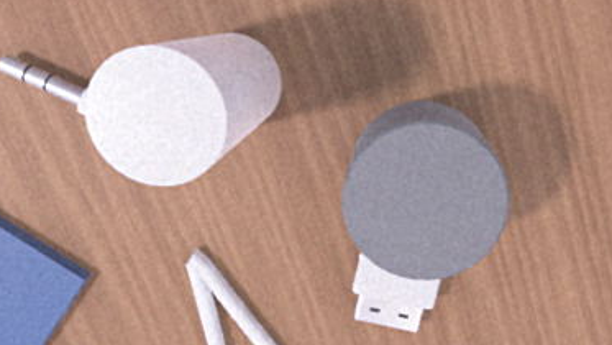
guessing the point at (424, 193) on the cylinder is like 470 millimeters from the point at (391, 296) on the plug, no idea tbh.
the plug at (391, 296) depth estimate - 232 millimeters
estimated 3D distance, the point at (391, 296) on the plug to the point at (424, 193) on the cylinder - 60 millimeters
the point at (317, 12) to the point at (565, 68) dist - 89 millimeters
